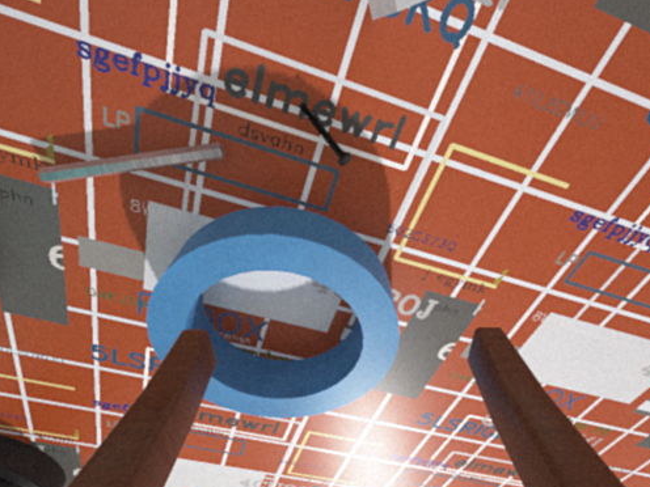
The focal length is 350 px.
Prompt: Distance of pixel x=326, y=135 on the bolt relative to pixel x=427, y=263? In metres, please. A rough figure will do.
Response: Approximately 0.07m.

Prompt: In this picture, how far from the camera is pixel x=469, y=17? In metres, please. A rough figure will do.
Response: Approximately 0.11m.

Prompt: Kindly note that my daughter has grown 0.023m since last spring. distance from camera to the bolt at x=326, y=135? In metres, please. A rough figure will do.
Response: Approximately 0.13m.

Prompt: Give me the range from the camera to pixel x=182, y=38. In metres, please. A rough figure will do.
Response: Approximately 0.12m.

